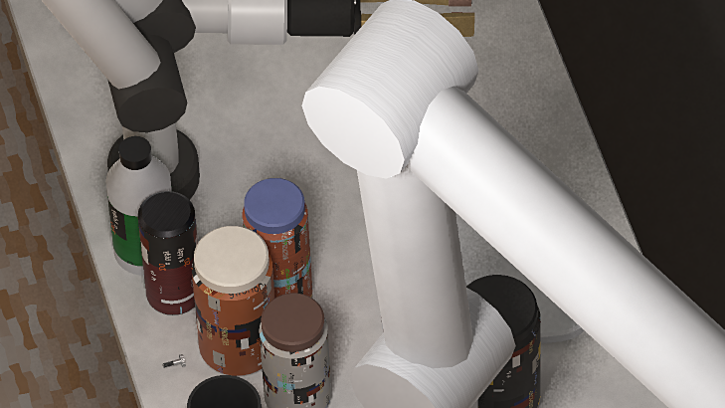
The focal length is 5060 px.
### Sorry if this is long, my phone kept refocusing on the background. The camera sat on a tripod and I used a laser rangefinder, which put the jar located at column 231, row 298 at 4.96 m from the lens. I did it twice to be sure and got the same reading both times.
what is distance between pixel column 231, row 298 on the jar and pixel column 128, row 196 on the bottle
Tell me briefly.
Straight line: 0.17 m.

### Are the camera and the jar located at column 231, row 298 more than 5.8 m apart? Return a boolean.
False

